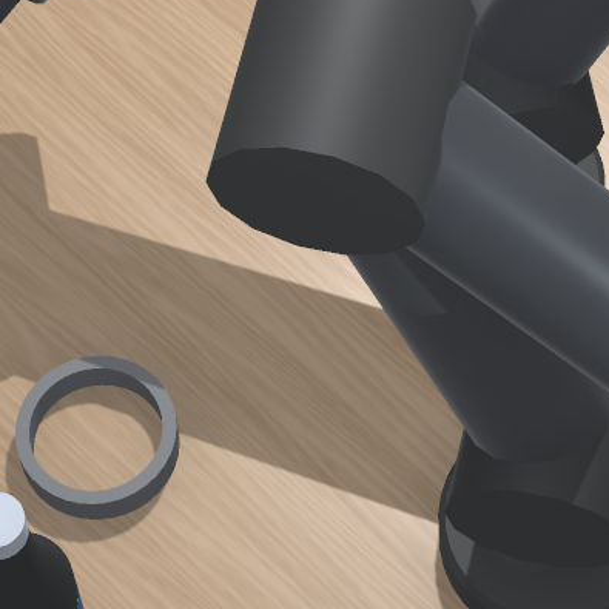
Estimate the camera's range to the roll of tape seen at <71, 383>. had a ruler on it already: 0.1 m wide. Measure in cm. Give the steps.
Actual size ~ 10.0 cm (from the question)
Edges: (19, 457), (174, 418)
Size in the image = sqrt((174 - 19)**2 + (457 - 418)**2) = 160 px
Focal length ~ 3630 px
Depth = focal length * actual size / size in the image = 3630 * 10.0 / 160 = 226.9 cm
